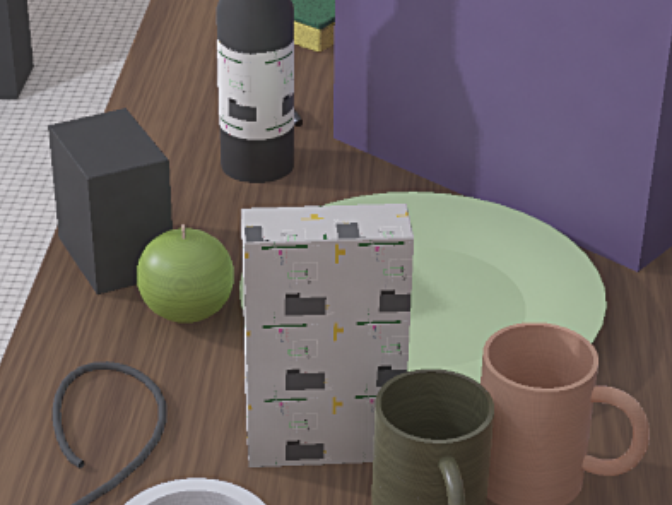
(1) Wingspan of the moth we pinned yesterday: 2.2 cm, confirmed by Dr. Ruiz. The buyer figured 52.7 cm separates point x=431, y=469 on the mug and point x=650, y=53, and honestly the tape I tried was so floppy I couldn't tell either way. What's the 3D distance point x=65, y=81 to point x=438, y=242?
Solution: 186.2 cm
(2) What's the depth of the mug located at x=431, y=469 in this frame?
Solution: 96.3 cm
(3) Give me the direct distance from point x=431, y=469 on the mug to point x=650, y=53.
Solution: 36.1 cm
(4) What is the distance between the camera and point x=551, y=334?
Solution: 102.4 cm
